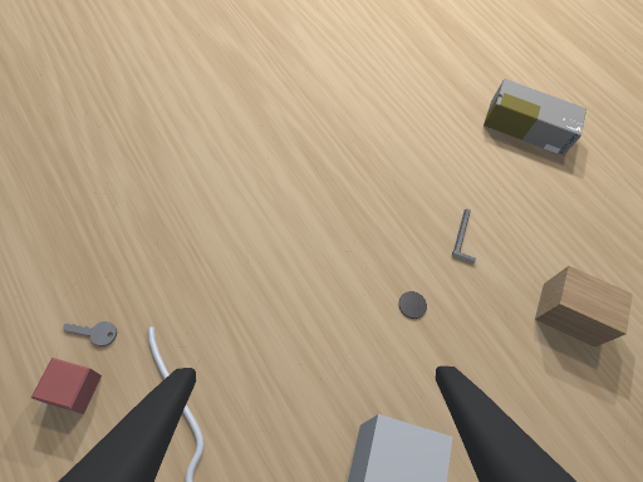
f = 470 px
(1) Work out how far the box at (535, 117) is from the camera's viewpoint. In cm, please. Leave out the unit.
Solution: 45.7
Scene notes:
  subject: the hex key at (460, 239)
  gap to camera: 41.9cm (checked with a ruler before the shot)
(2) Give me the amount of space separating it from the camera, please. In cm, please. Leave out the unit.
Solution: 41.9
